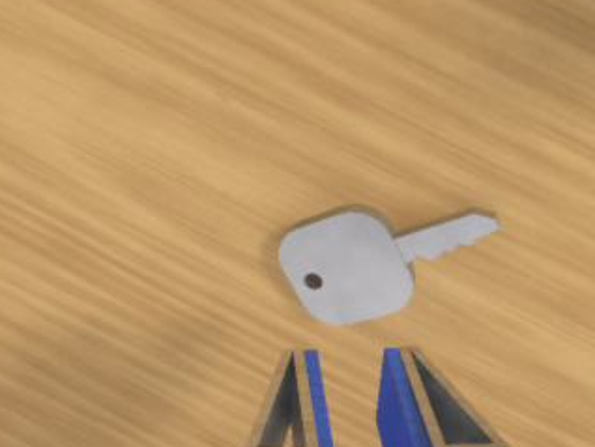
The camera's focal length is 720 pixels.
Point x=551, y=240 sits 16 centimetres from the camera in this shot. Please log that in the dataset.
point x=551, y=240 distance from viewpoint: 16 centimetres
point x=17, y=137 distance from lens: 18.4 centimetres
